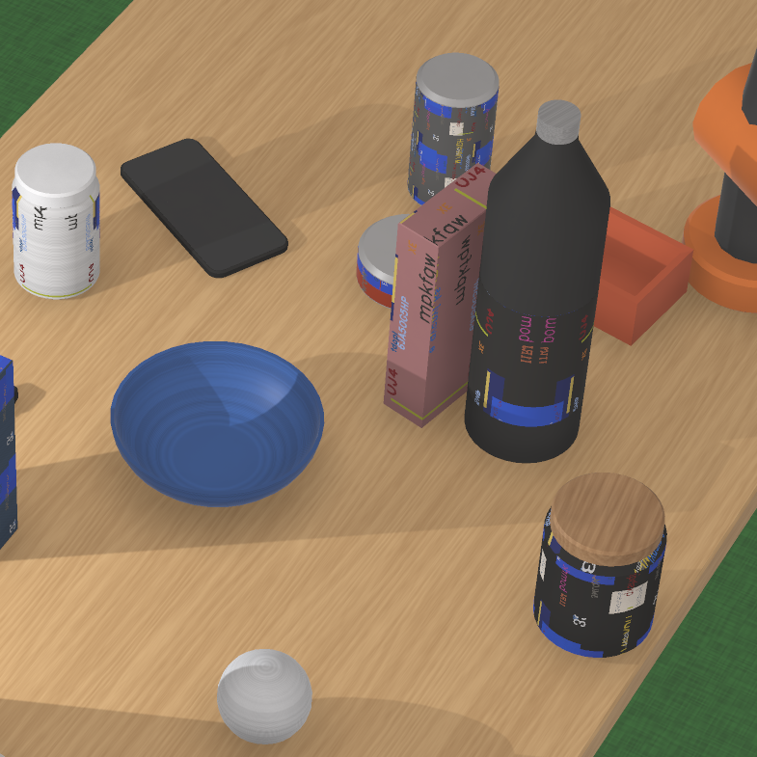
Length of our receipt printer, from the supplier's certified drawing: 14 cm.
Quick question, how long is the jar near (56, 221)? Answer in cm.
12 cm
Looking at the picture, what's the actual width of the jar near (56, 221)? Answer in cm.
7 cm
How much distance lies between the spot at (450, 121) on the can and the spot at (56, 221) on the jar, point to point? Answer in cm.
33 cm
